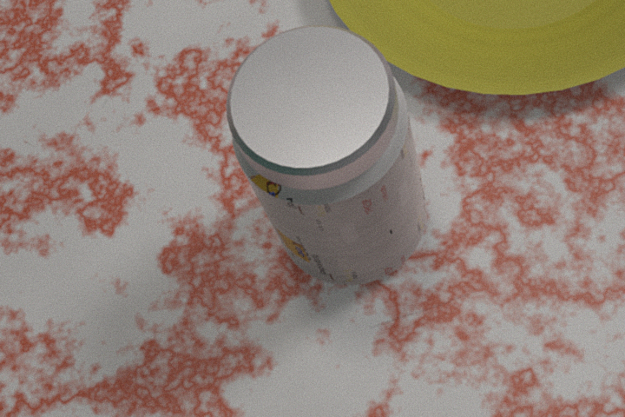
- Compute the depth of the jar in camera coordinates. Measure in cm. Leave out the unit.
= 36
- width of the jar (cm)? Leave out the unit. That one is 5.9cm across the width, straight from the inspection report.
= 5.9
